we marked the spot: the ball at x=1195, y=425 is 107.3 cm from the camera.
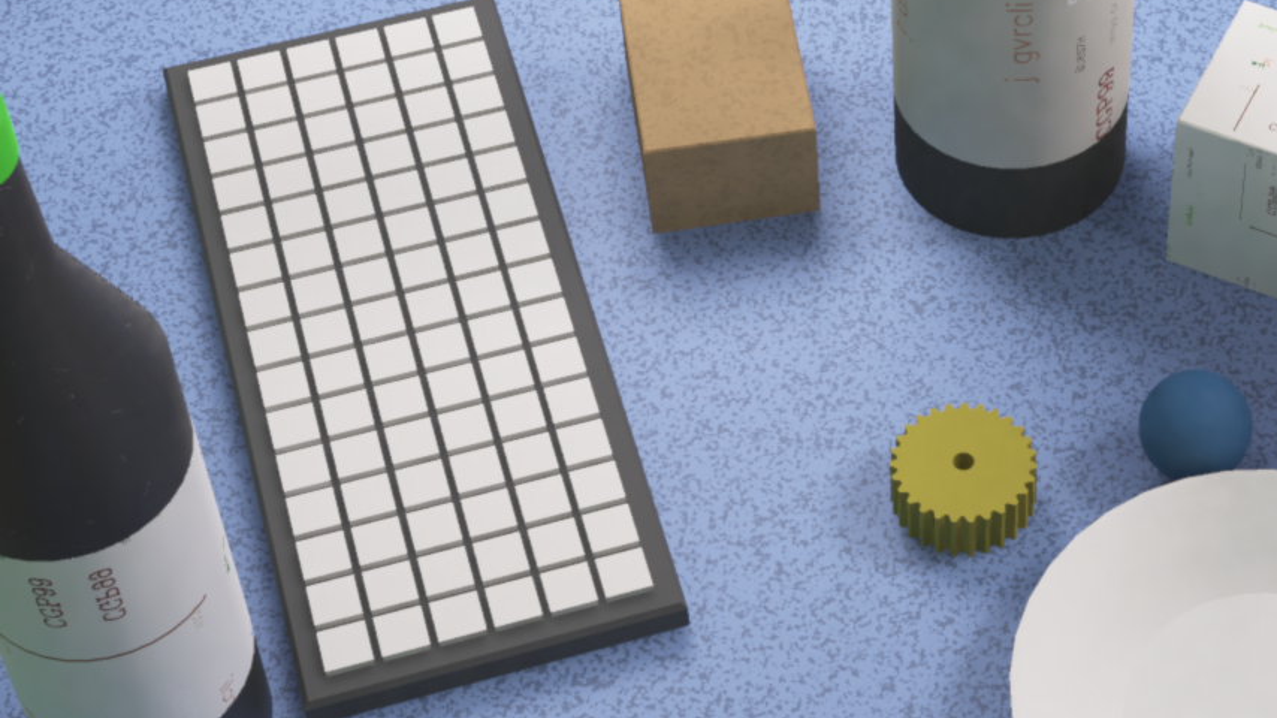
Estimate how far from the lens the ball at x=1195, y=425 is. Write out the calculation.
Depth ≈ 107.3 cm (given)
No estimate is needed, so the answer is 107.3 cm.
